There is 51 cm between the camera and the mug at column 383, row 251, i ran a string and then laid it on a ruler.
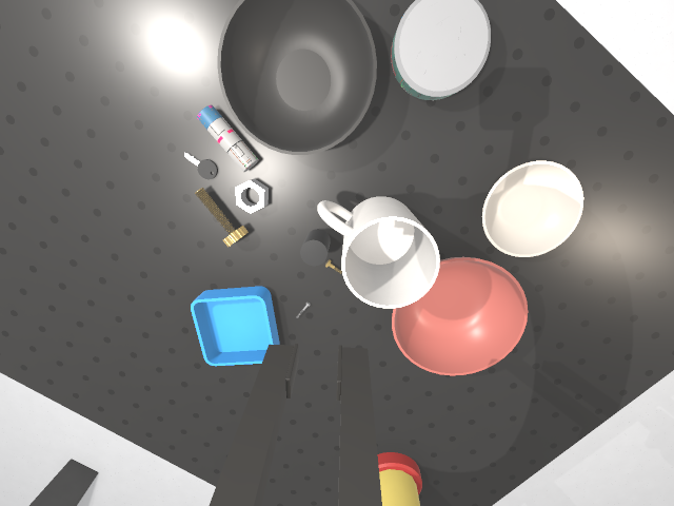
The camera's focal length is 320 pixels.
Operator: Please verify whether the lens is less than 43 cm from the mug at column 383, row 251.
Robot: no
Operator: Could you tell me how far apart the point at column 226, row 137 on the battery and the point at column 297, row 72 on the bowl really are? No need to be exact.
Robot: about 13 cm
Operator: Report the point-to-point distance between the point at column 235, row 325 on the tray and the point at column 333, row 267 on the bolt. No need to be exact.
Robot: about 21 cm
